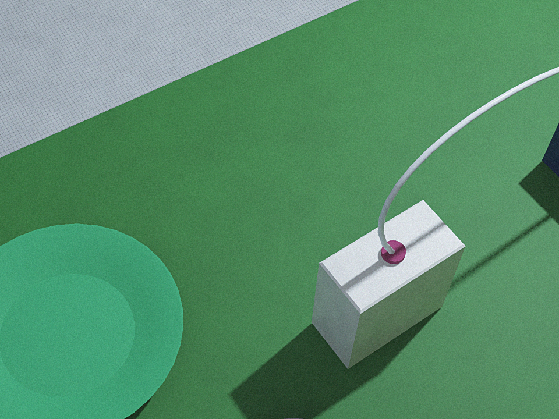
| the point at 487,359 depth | 0.933 m |
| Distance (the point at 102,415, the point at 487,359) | 0.375 m |
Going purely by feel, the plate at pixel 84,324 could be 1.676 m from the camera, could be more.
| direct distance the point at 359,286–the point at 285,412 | 0.157 m |
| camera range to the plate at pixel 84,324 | 0.937 m |
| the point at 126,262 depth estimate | 0.965 m |
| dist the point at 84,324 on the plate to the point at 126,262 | 0.076 m |
